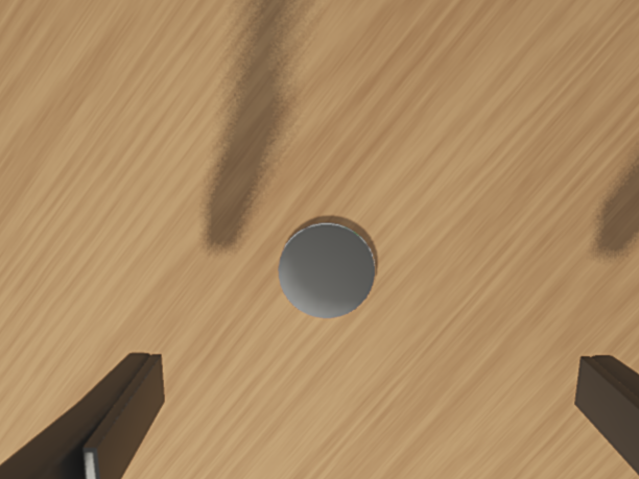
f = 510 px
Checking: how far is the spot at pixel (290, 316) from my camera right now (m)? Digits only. 0.129
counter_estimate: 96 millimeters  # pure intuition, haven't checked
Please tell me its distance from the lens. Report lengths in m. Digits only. 0.129
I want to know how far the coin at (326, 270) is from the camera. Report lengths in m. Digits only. 0.125
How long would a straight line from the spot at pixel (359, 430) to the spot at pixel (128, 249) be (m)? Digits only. 0.076
